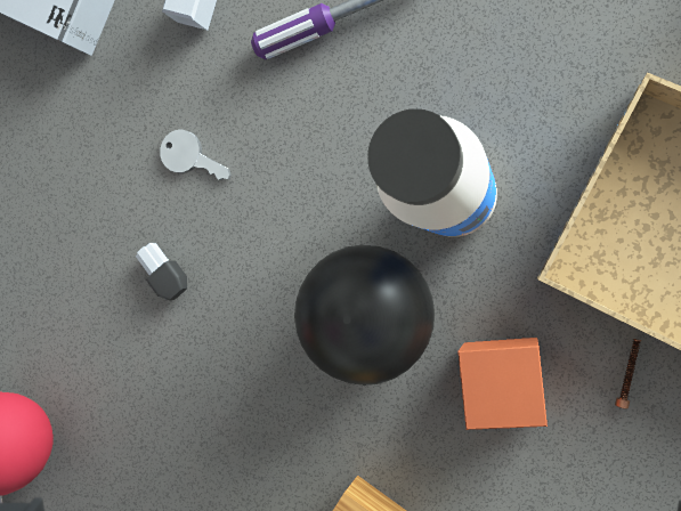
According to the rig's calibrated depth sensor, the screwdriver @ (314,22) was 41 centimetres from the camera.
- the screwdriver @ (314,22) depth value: 41 centimetres
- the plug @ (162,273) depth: 43.9 centimetres
